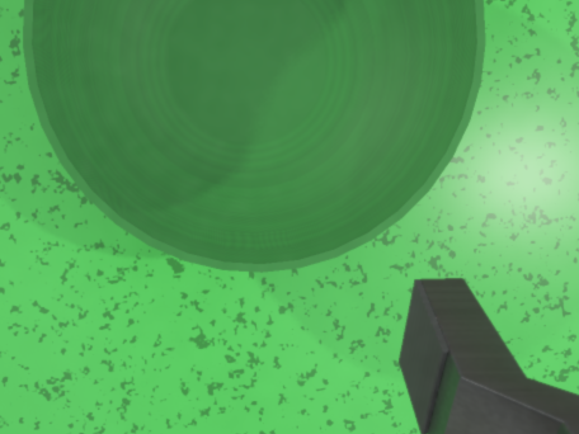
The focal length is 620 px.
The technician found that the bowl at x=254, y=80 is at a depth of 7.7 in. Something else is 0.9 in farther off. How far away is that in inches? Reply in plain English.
That comes to 8.6 in.
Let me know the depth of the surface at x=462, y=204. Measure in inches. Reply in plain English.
The z-distance from the camera to the surface at x=462, y=204 is 8.4 in.
